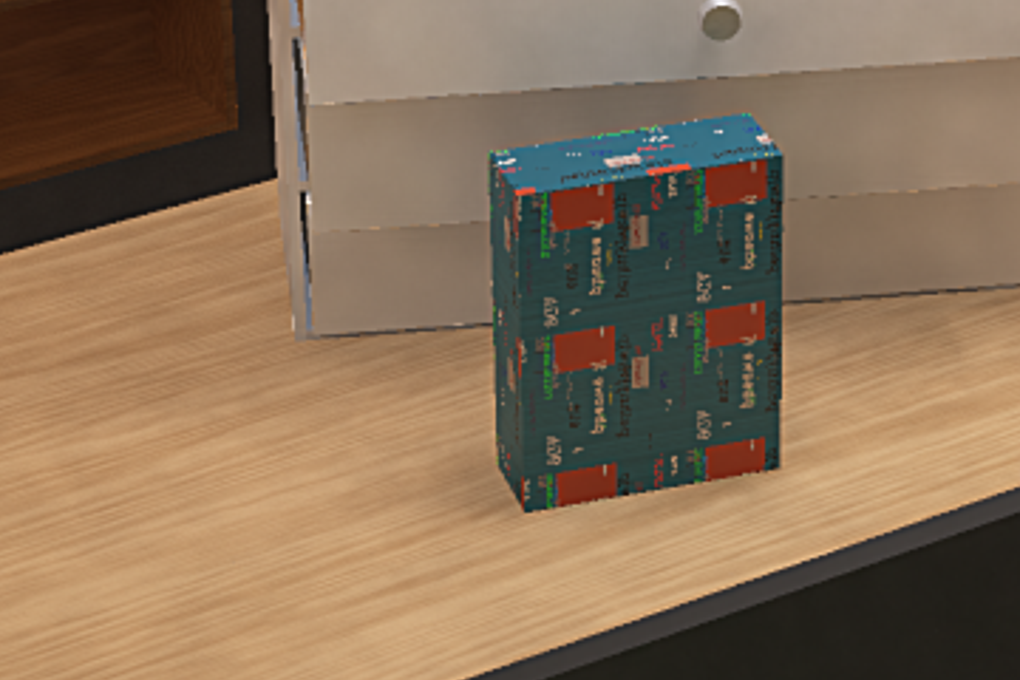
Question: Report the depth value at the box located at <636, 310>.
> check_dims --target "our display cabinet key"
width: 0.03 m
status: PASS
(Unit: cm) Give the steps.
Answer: True size: about 17.5 cm
Endpoints: (495, 317), (781, 308)
Size in the image = sqrt((781 - 495)^2 + (317 - 308)^2) = 286 px
Focal length: about 3880 px
Depth = focal length * true size / size in the image = 3880 * 17.5 / 286 = 237.4 cm
